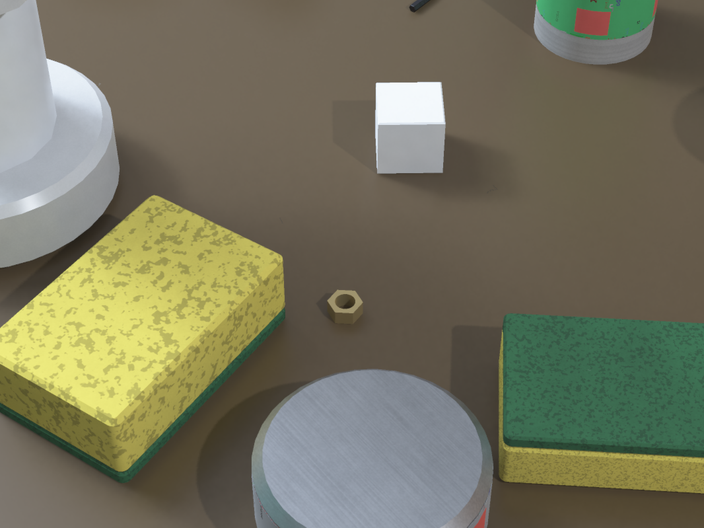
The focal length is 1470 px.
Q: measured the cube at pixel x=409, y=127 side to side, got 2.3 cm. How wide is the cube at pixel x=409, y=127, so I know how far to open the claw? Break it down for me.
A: Real size ≈ 2.3 cm, as given
So the width is 2.3 cm.
